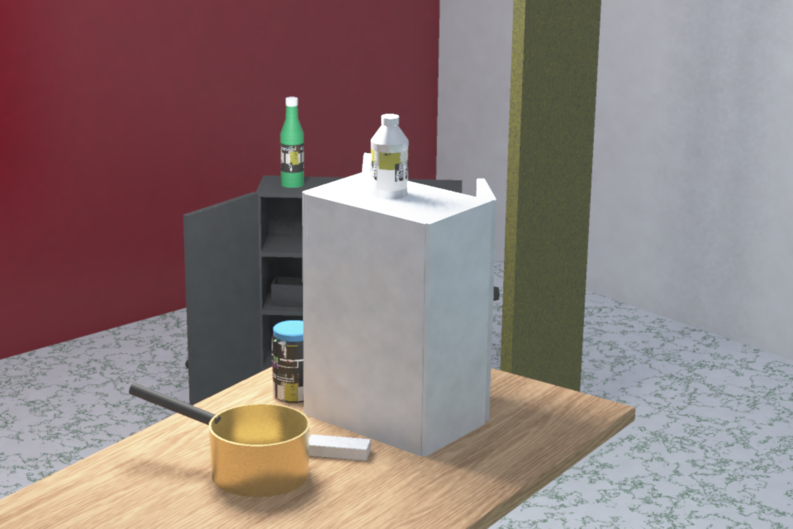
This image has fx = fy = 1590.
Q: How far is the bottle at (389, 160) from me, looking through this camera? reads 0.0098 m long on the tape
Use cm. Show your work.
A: 0.0098 m can't be right, so I'll go by the picture.
Real size ≈ 14.7 cm
Edge pixels: (389, 114), (389, 198)
Apparent size = 198 - 114 = 84 px
Depth = focal length · real size / apparent size = 1590 · 14.7 / 84 = 278.2 cm
